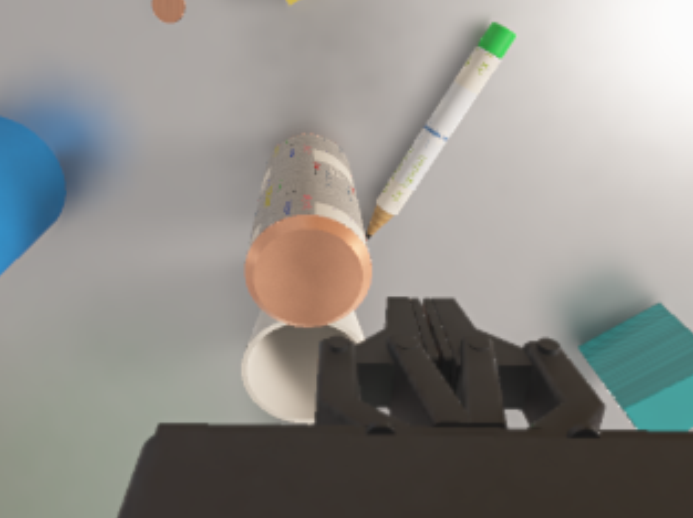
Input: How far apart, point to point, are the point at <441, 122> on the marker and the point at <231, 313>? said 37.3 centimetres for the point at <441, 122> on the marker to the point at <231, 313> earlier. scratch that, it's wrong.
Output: Going straight from the point at <441, 122> on the marker to the point at <231, 313> covers 19.1 centimetres.
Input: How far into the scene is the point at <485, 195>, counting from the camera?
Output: The point at <485, 195> sits 36.3 centimetres from the camera.
